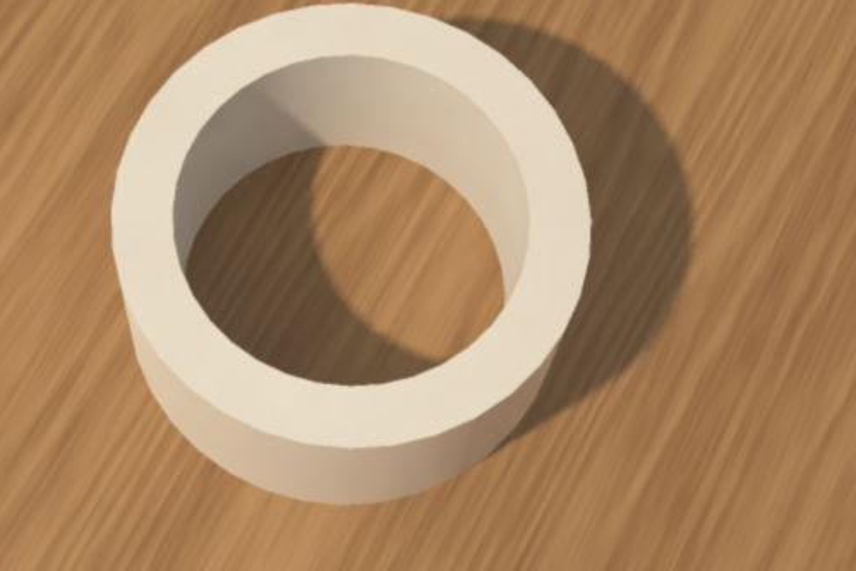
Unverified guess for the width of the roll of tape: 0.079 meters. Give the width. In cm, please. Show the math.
Depth ≈ 39.4 cm
Opposite edges: (126, 302), (587, 200)
Apparent span = √((587 - 126)² + (302 - 200)²) = 472 px
Focal length ≈ 1870 px
Real span = depth × apparent span / focal length = 39.4 × 472 / 1870 = 9.9 cm
